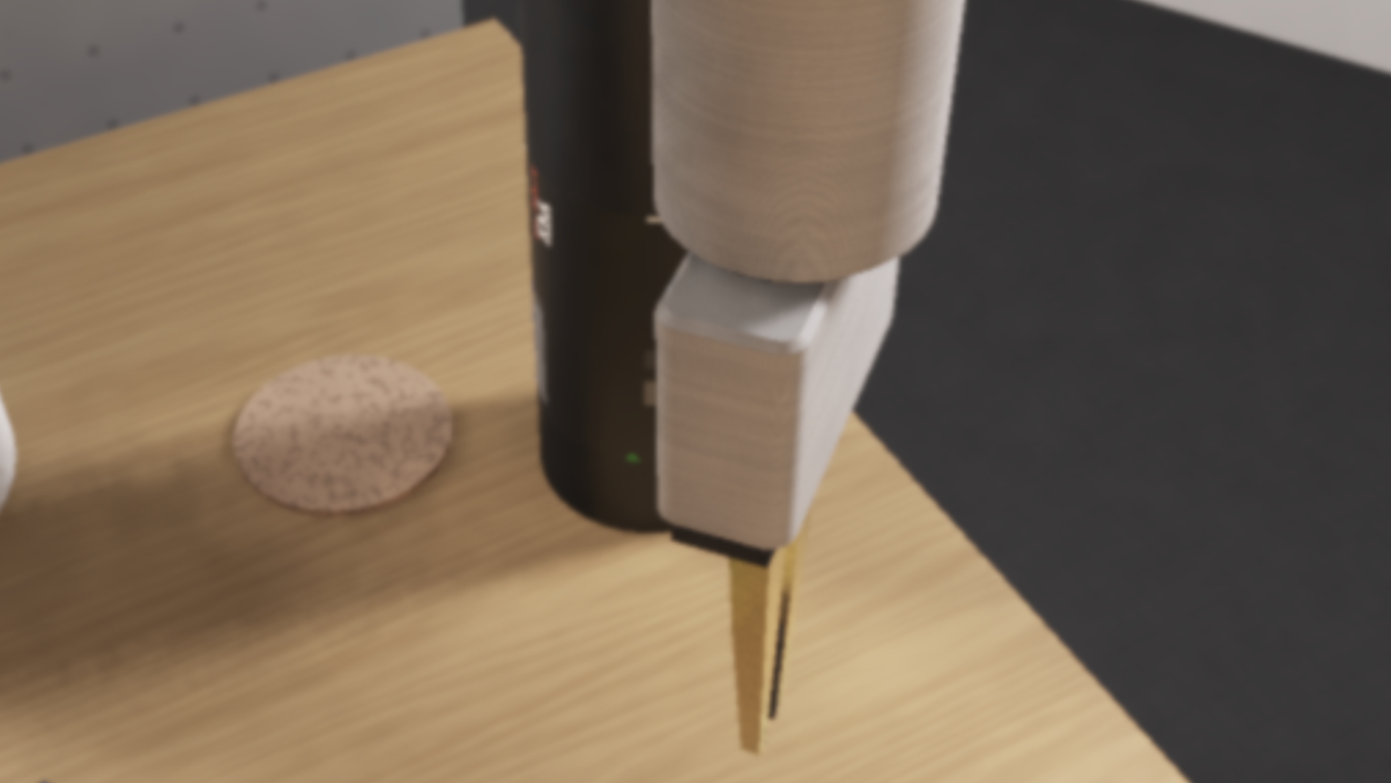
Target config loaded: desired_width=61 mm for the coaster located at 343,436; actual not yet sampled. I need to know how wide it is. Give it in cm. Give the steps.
Depth ≈ 68.0 cm
Edges: (236, 436), (450, 436)
Size in the image = 450 - 236 = 214 px
Focal length ≈ 1690 px
Actual size = depth · size in the image / focal length = 68.0 · 214 / 1690 = 8.6 cm
